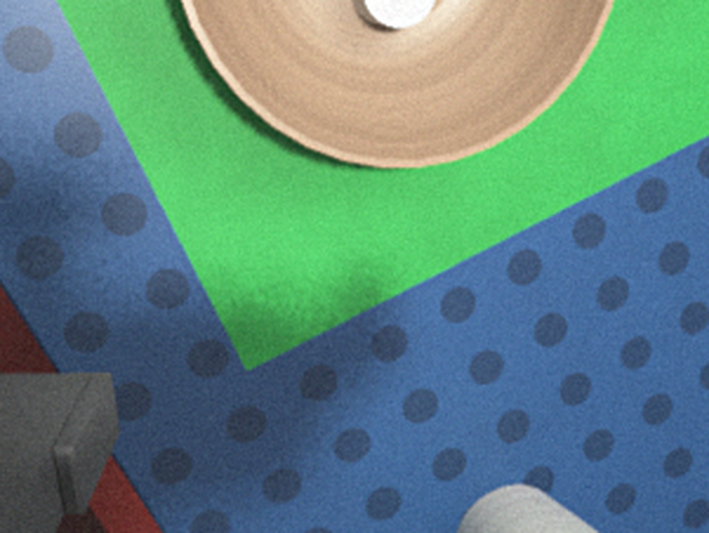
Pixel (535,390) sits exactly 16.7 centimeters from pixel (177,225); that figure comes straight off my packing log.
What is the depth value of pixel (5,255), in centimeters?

31 centimeters

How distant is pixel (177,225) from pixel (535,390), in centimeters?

16.7 centimeters

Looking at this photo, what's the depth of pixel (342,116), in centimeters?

30 centimeters

